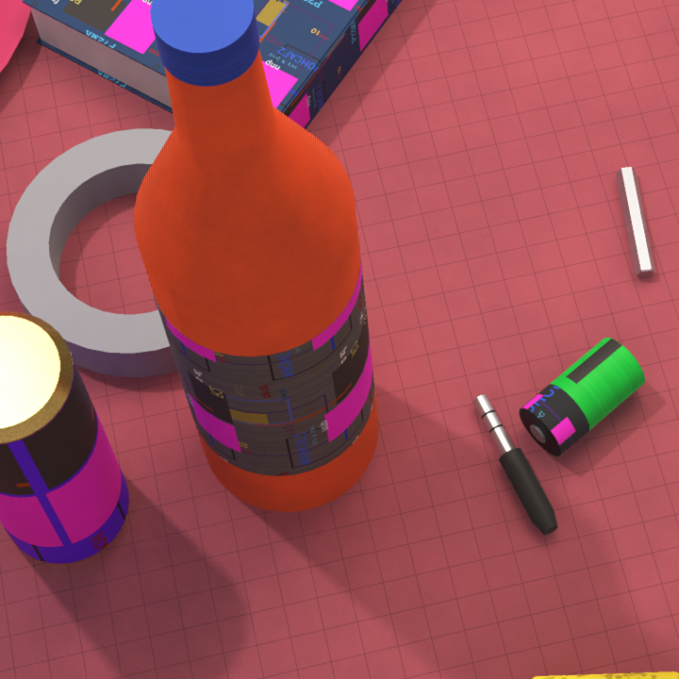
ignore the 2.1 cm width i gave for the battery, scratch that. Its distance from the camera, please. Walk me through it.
Physical size ≈ 2.5 cm
Edges: (562, 373), (602, 419)
Size in pixels = √((602 - 562)² + (419 - 373)²) = 61 px
Focal length ≈ 1900 px
Distance from the camera = focal length × physical size / size in pixels = 1900 × 2.5 / 61 = 77.9 cm
